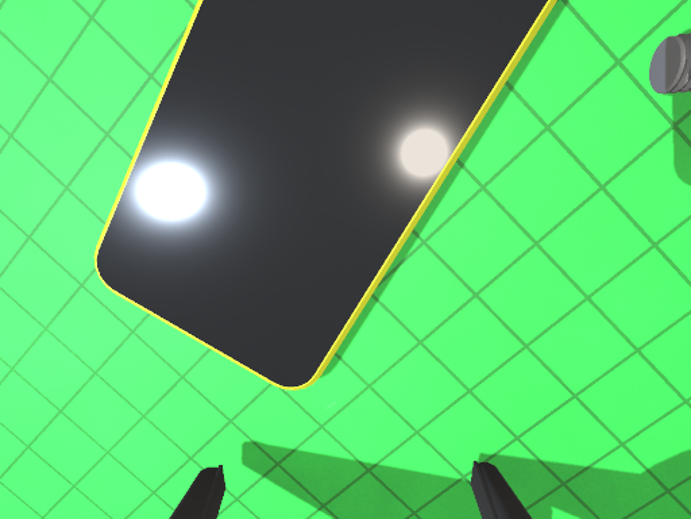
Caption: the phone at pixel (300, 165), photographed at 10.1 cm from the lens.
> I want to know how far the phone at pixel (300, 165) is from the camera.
10.1 cm
